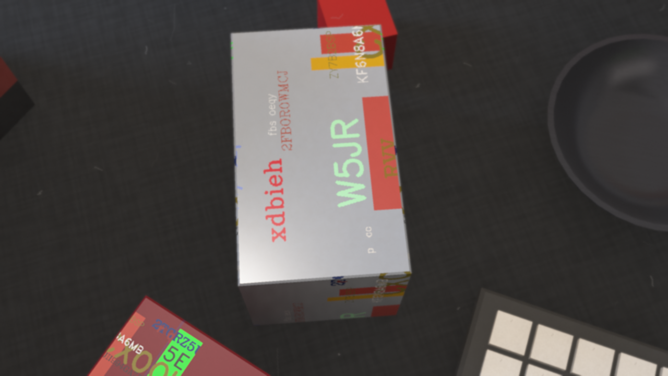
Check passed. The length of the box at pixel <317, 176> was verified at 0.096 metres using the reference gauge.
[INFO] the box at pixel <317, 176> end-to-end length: 0.096 metres
